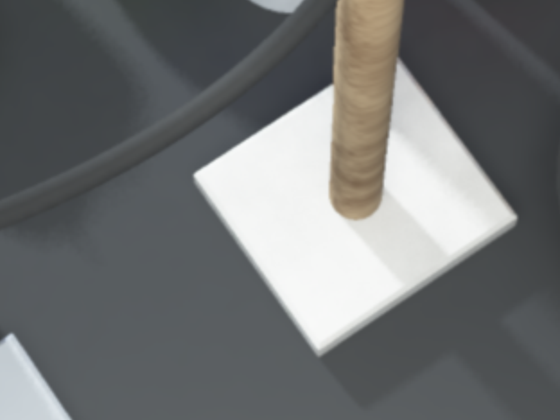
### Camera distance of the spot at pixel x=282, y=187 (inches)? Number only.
43.5

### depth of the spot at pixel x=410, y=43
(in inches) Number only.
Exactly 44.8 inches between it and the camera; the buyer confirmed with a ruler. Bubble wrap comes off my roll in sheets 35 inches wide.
44.8

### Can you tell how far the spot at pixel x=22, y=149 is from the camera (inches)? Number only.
44.3

